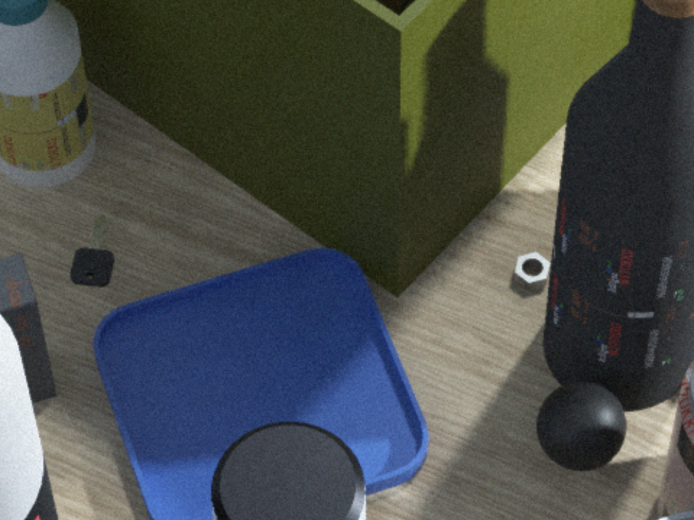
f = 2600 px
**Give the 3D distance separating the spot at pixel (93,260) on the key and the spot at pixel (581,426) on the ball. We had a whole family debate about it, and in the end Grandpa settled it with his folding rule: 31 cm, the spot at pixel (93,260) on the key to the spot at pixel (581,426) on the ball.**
31 cm

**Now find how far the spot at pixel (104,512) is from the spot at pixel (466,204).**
27.6 cm

